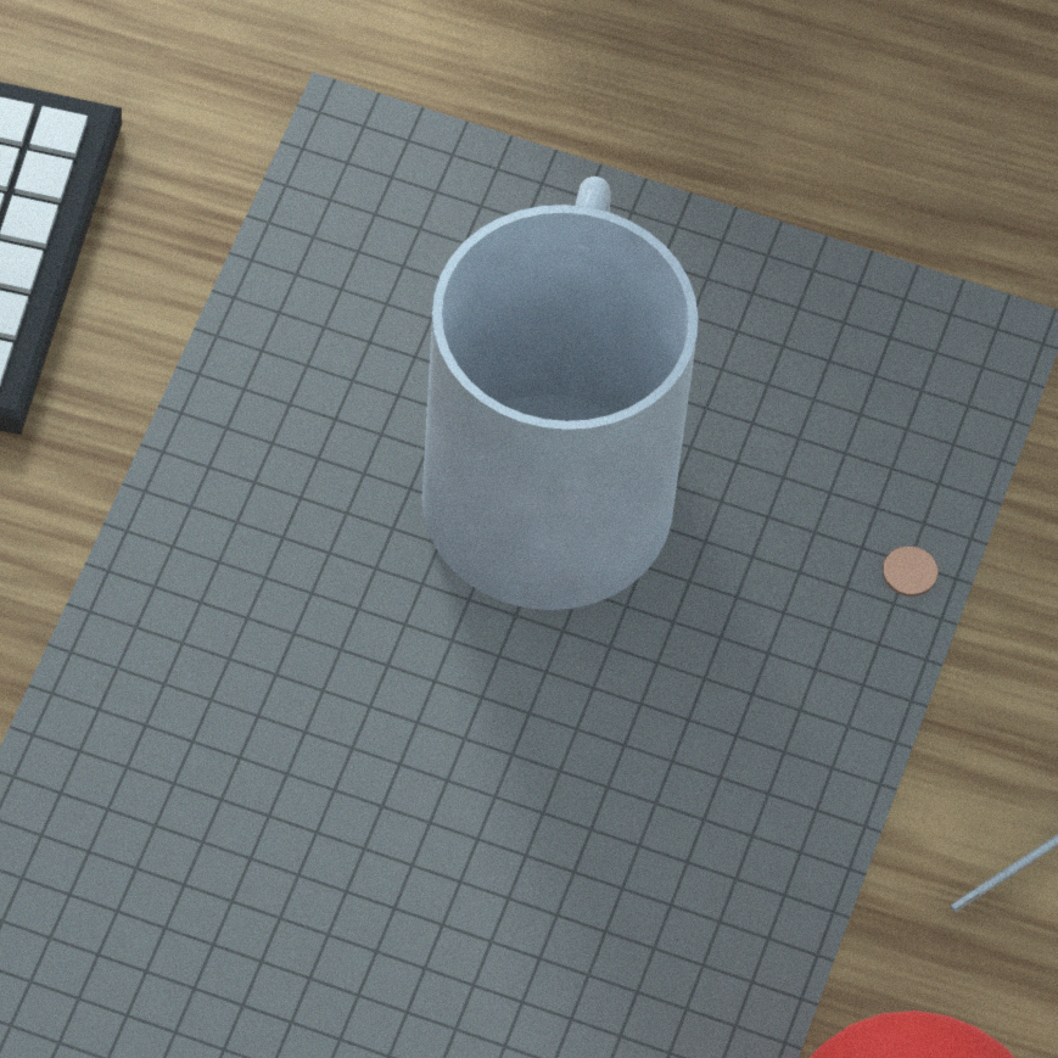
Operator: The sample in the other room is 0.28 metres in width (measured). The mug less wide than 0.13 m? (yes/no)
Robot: yes
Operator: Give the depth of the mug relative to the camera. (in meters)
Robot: ~1.8 m
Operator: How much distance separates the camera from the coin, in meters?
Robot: ~1.79 m
